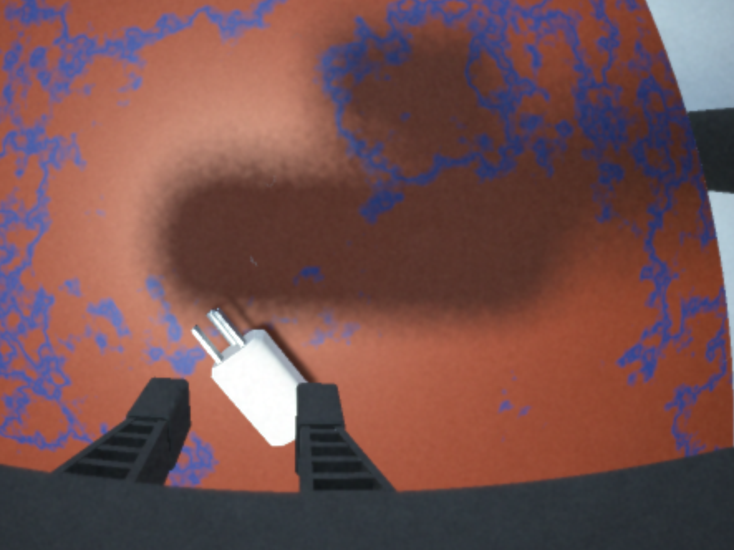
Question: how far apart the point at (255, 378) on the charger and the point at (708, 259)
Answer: Around 248 mm, point to point.

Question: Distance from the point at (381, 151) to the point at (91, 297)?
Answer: My estimate is 149 mm.

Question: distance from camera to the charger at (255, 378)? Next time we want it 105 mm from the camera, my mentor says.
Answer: Close to 204 mm.

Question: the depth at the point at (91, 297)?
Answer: Its depth is about 216 mm.

